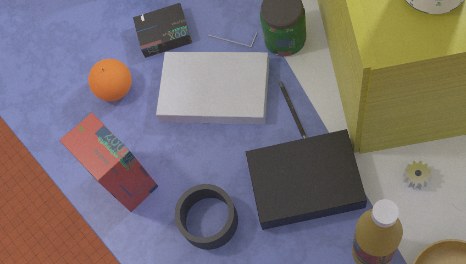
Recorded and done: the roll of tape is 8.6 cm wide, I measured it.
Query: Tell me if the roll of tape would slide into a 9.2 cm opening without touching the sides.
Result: yep
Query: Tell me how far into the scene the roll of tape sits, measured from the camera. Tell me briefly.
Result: 84.6 cm from the camera.
